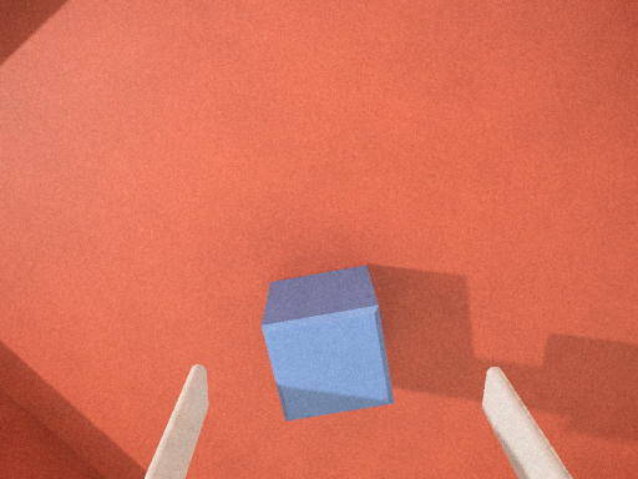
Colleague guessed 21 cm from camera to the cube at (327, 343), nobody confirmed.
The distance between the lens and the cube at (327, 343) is 11.3 cm.
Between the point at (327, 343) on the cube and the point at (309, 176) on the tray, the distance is 4.5 cm.
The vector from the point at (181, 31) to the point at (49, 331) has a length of 9.5 cm.
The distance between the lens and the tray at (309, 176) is 12.8 cm.
